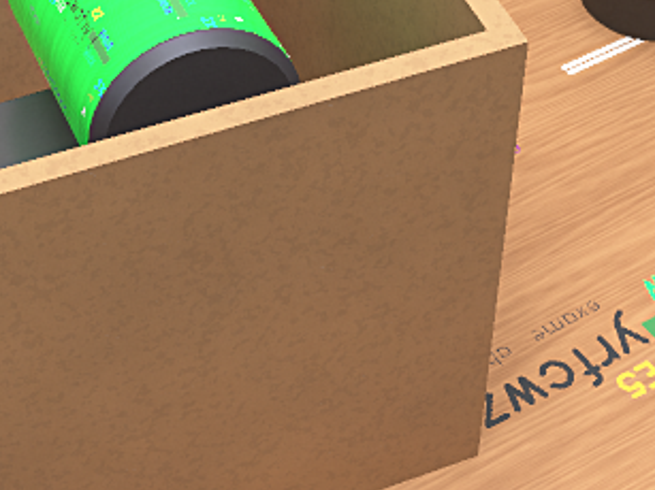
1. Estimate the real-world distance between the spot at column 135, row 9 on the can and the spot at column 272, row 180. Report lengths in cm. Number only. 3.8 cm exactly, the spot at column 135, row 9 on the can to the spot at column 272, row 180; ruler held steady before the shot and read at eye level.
3.8
